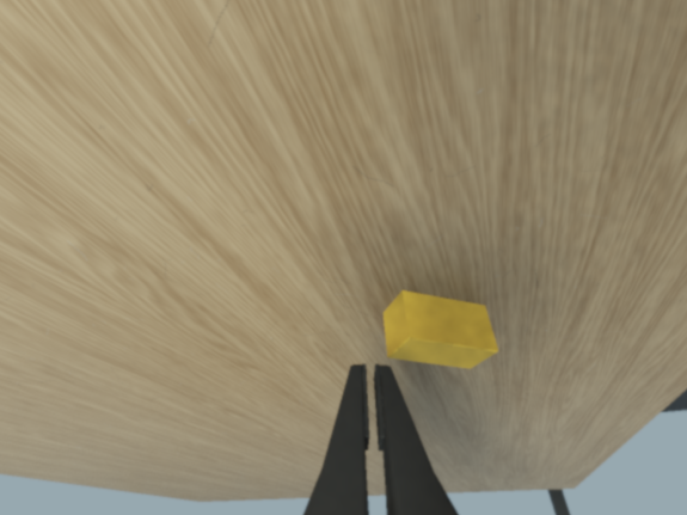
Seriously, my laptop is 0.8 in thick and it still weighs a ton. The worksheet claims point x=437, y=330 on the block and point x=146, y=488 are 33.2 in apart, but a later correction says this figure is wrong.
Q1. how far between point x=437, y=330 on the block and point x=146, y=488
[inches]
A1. roughly 36.4 in

